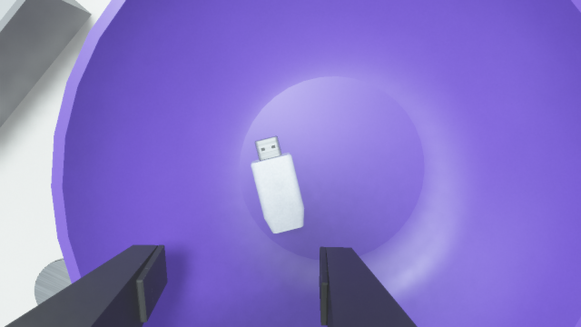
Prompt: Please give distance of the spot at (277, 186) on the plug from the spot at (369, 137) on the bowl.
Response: Approximately 1.5 inches.

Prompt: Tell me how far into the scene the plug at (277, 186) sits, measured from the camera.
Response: Approximately 6.9 inches.

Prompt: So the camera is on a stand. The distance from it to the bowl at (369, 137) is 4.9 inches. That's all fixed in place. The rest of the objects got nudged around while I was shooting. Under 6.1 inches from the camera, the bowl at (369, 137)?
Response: Yes.

